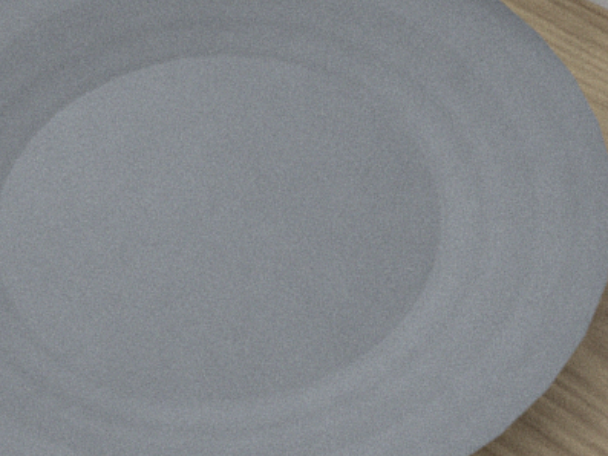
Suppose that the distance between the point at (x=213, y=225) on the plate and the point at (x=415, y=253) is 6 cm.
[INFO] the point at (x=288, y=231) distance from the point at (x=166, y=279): 4 cm
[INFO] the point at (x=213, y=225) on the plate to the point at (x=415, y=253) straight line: 6 cm
